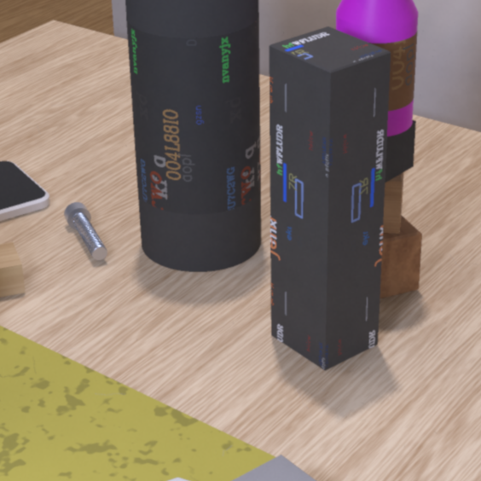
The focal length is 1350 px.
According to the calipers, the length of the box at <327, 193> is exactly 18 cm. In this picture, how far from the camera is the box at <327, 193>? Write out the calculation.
Real size = 18.0 cm (from the question)
Edge pixels: (330, 26), (330, 367)
Size in the image = 367 - 26 = 341 px
Distance from the camera = focal length * real size / size in the image = 1350 * 18.0 / 341 = 71.3 cm
